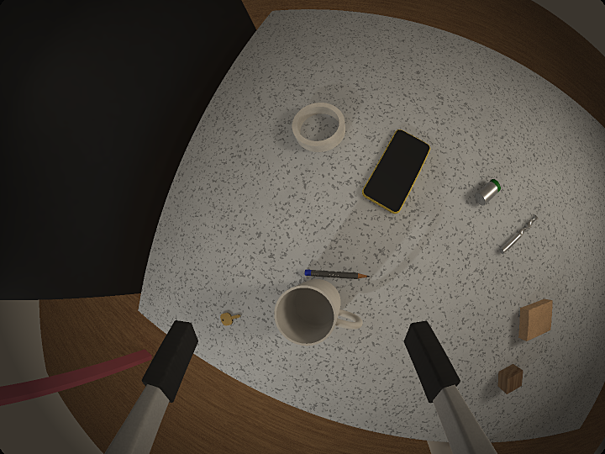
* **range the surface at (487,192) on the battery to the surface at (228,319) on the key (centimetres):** 51.5
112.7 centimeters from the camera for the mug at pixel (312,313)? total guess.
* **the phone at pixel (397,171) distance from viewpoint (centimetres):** 36.2
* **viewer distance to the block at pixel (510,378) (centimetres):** 23.3
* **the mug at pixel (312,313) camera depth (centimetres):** 36.5
